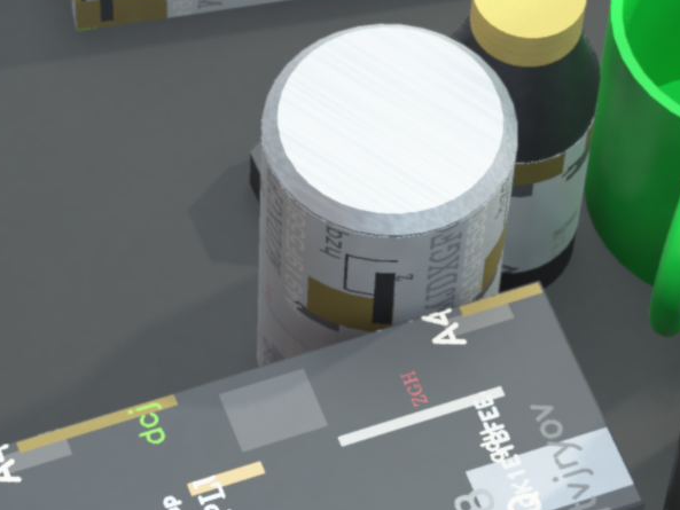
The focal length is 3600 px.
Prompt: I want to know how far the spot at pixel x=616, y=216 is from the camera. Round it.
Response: approximately 104 cm

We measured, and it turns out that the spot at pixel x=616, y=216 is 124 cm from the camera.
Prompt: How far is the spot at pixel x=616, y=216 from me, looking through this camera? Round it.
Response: 124 cm

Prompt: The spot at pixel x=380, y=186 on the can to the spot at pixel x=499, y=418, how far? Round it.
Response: approximately 8 cm

